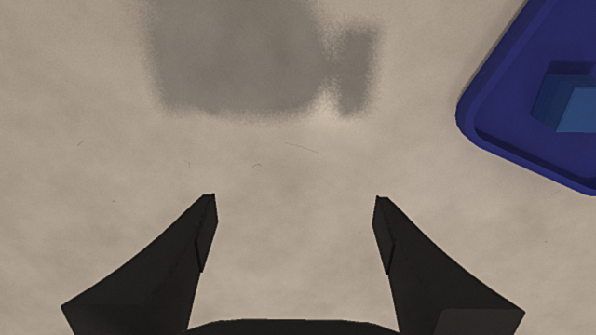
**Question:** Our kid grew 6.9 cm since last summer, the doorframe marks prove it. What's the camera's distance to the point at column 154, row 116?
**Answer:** 21.9 cm.

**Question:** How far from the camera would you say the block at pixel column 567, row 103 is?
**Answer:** 18.6 cm.

